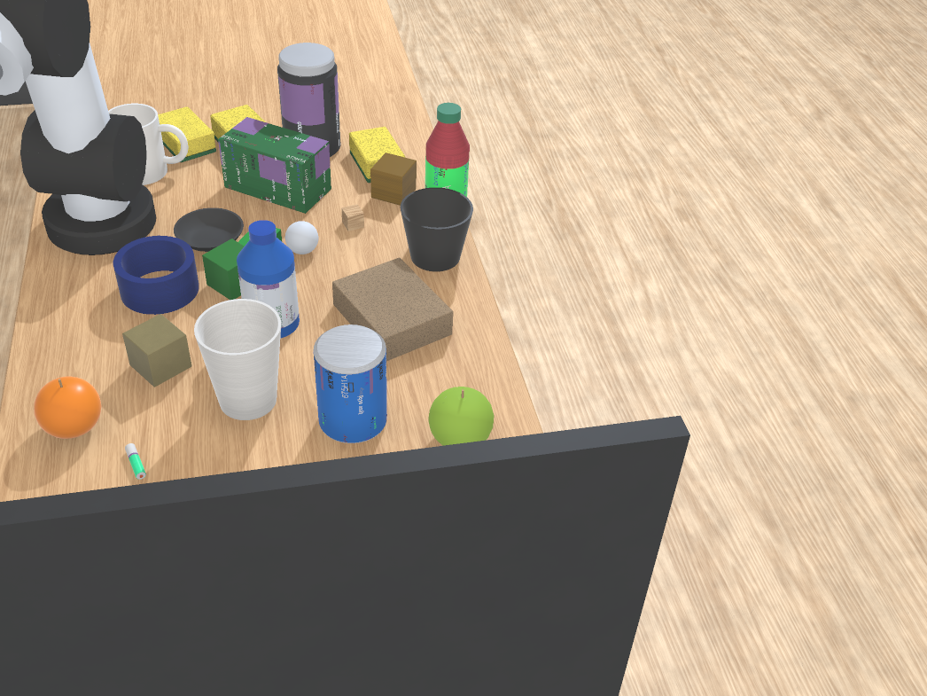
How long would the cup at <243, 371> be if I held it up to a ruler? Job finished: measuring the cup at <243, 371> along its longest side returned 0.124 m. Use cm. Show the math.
Physical size: about 12.4 cm, as given
There's nothing to calculate: the length is 12.4 cm.
